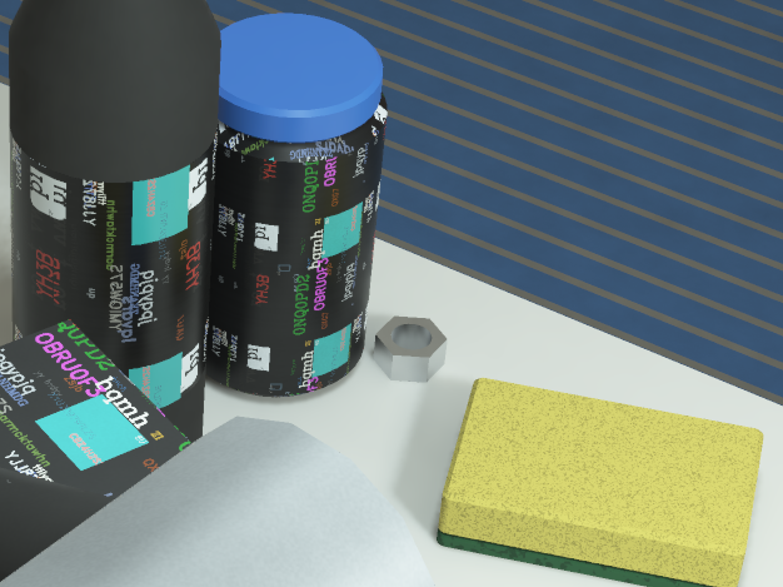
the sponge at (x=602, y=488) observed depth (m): 1.04
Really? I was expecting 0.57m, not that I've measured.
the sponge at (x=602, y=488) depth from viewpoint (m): 1.04
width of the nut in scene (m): 0.03
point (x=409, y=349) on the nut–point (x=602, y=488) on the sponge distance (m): 0.12
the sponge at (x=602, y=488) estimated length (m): 0.11
